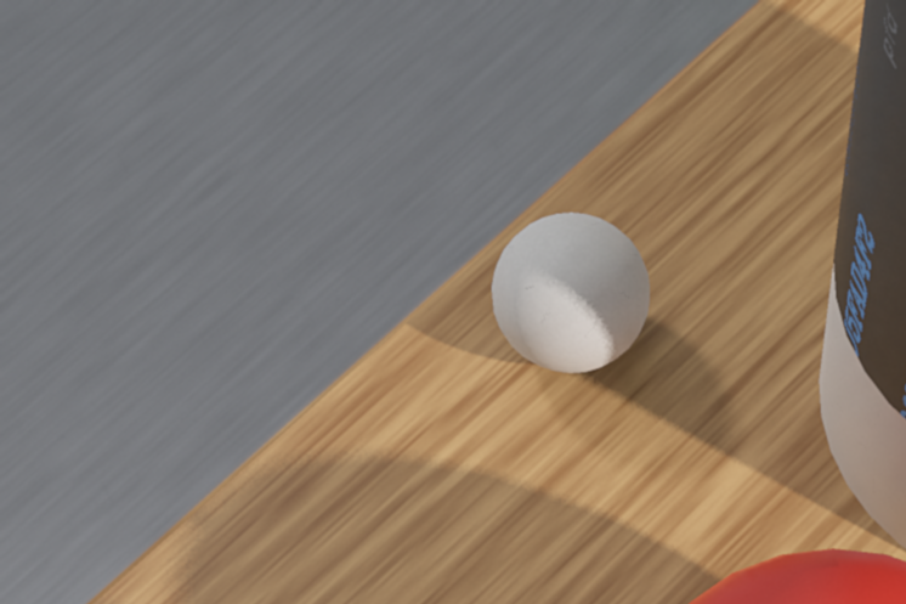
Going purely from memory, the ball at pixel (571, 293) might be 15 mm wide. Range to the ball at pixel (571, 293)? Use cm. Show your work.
True size ≈ 2.9 cm
Edges: (492, 292), (649, 292)
Apparent size = 649 - 492 = 157 px
Focal length ≈ 2520 px
Distance = focal length * true size / apparent size = 2520 * 2.9 / 157 = 46.5 cm
